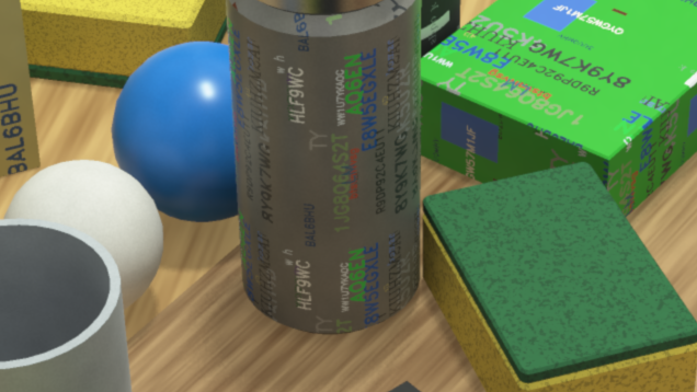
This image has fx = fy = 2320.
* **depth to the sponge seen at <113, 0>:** 0.926 metres
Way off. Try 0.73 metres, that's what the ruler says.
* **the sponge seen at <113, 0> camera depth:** 0.73 metres
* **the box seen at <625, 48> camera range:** 0.7 metres
